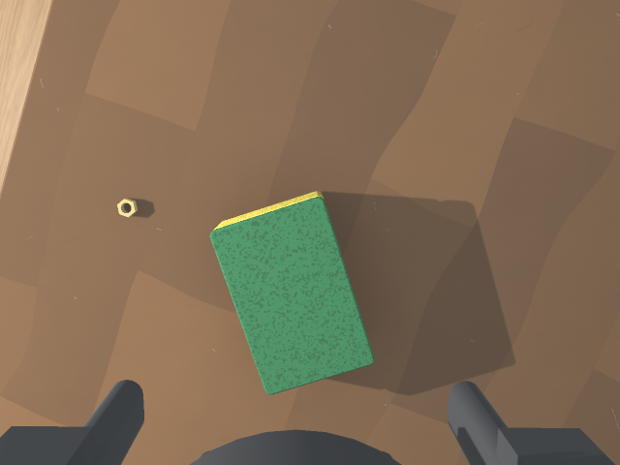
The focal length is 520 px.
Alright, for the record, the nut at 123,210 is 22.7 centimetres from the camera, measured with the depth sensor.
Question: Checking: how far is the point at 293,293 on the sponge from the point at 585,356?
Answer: 14.2 centimetres

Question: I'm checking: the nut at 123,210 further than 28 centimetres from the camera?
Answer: no

